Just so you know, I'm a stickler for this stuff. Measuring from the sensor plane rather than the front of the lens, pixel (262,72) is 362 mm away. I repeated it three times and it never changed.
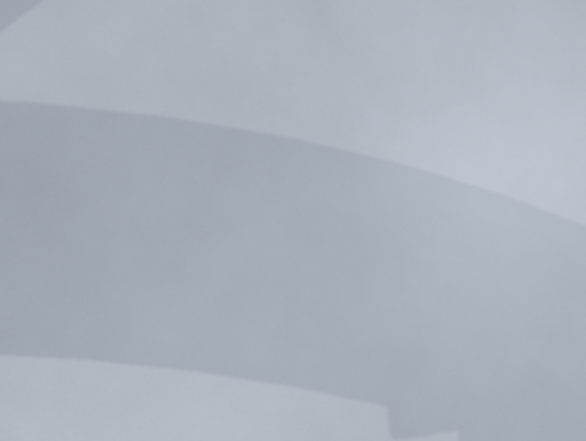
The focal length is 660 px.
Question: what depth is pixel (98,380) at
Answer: The depth is 316 mm.

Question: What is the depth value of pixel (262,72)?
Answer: It's 362 mm, as stated.

